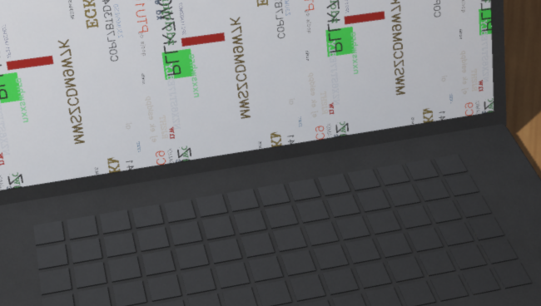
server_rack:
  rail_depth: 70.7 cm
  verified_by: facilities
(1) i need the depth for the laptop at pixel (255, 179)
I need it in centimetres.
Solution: Somewhere near 63.5 cm.
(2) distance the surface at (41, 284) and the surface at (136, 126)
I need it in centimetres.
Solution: Close to 11.2 cm.
